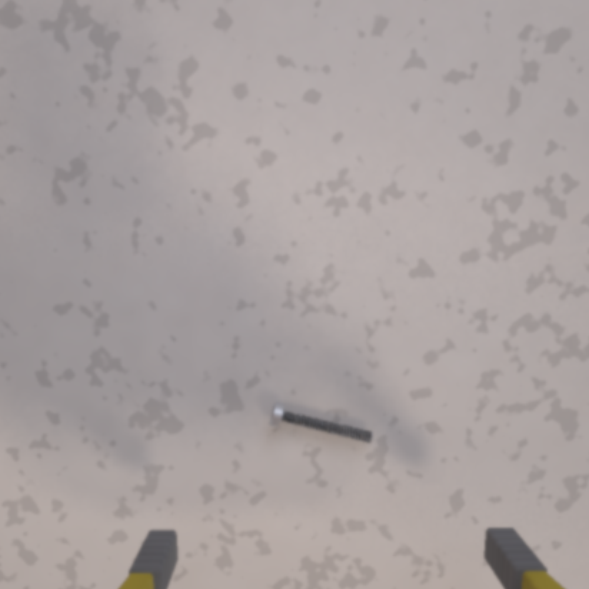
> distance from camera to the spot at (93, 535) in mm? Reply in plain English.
Along the camera's viewing axis, the spot at (93, 535) is 135 millimetres out.
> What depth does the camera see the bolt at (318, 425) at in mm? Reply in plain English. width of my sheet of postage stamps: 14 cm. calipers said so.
Relative to the camera, the bolt at (318, 425) sits at a depth of 129 millimetres.
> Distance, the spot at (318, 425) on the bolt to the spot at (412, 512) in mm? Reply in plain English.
As the crow flies, the spot at (318, 425) on the bolt to the spot at (412, 512) is 45 millimetres.
